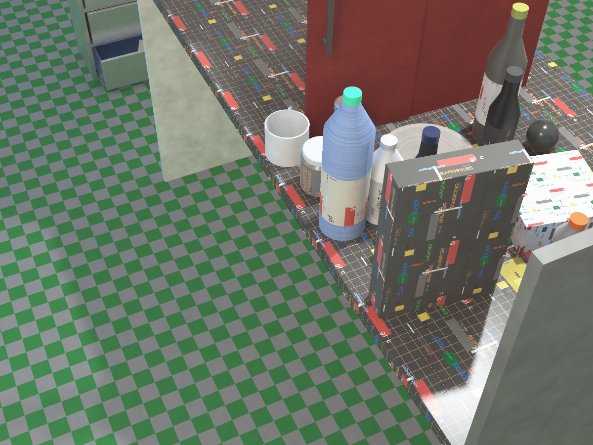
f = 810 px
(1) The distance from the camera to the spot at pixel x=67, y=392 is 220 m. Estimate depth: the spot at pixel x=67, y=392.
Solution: That 220 m doesn't fit this picture. I'd estimate 215.8 centimetres.
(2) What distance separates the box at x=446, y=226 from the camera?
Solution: about 124.5 centimetres
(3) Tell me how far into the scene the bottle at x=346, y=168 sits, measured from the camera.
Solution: about 136.6 centimetres
